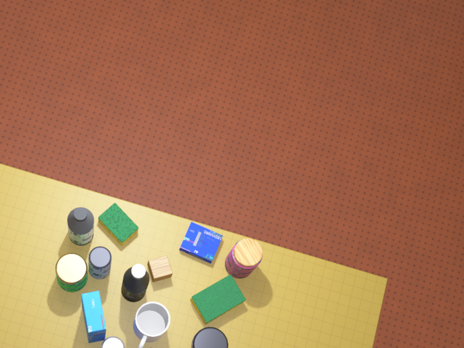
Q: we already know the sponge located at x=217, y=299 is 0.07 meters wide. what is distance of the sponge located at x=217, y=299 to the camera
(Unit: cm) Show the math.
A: Real span = 7.0 cm (from the question)
Edges: (209, 285), (225, 312)
Apparent span = sqrt((225 - 209)^2 + (312 - 285)^2) = 31 px
Focal length ≈ 900 px
Depth = focal length * real span / apparent span = 900 * 7.0 / 31 = 203.2 cm
